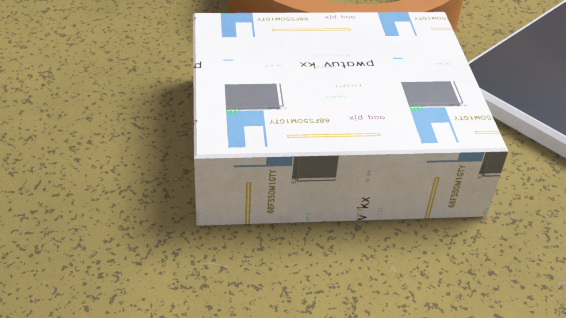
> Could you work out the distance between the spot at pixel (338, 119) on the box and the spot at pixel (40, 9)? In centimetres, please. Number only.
15.3
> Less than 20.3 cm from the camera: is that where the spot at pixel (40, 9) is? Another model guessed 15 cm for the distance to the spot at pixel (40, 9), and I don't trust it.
No.
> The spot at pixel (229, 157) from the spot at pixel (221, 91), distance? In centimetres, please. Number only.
2.9
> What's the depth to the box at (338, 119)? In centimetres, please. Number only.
22.5
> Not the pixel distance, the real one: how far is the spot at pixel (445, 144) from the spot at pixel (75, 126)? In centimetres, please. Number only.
12.3
